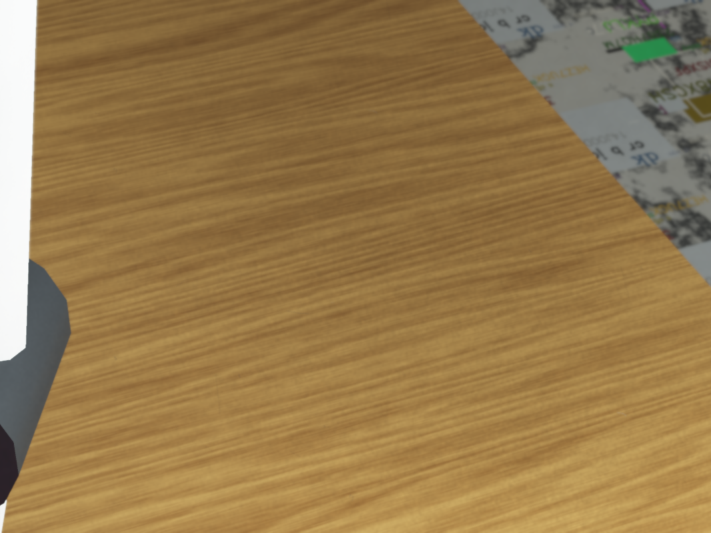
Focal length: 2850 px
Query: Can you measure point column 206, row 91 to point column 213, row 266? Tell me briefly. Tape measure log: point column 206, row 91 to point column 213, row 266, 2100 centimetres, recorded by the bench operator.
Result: Roughly 12.7 centimetres. The 2100 centimetres figure must have the wrong number or unit.
